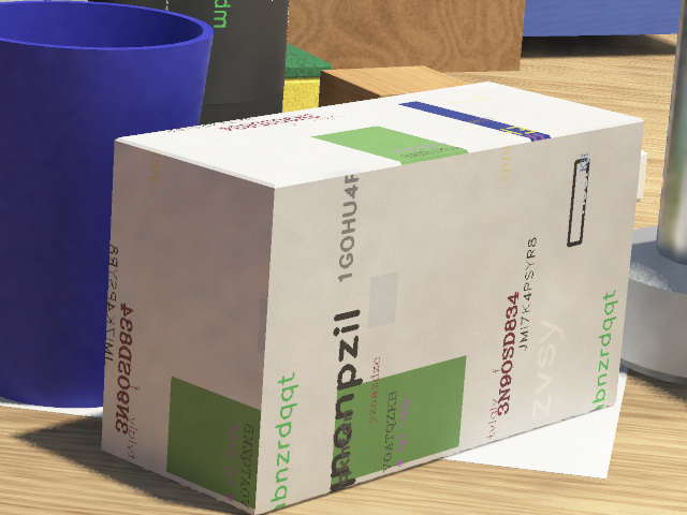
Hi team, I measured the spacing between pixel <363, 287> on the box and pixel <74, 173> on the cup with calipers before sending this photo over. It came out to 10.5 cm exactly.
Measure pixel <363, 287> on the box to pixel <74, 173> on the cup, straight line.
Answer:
10.5 cm
